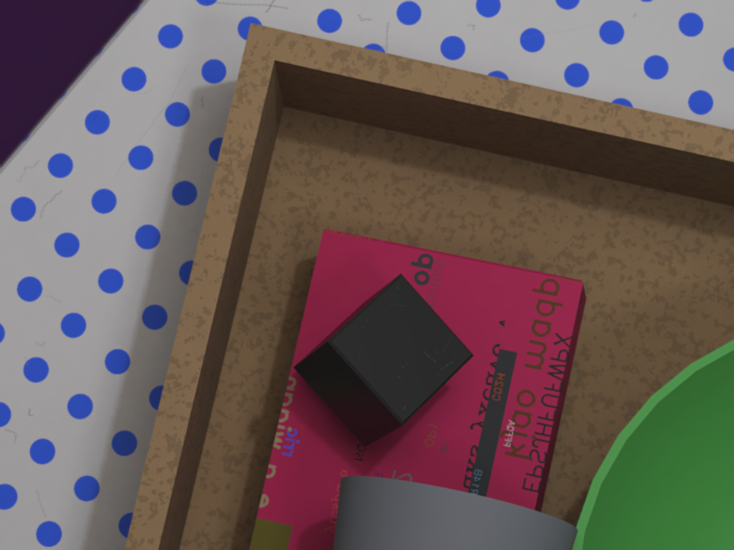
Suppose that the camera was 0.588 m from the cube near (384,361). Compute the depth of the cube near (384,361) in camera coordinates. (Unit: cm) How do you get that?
Distance ≈ 58.8 cm (your figure)
No estimate is needed, so the answer is 58.8 cm.
